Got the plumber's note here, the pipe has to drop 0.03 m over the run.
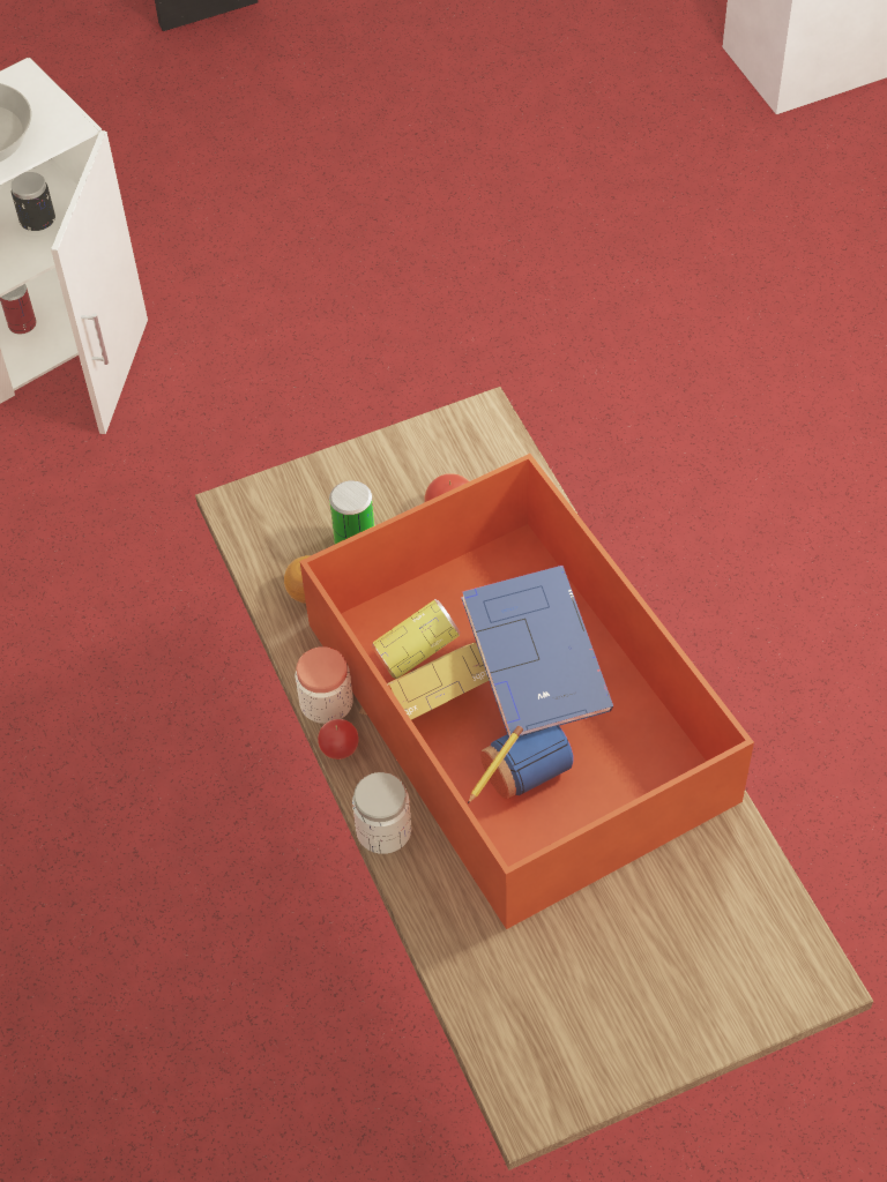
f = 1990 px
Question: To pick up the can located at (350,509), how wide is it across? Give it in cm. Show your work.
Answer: Depth ≈ 308.6 cm
Edges: (332, 514), (372, 509)
Apparent size = √((372 - 332)² + (514 - 509)²) = 40 px
Actual size = depth × apparent size / focal length = 308.6 × 40 / 1990 = 6.2 cm
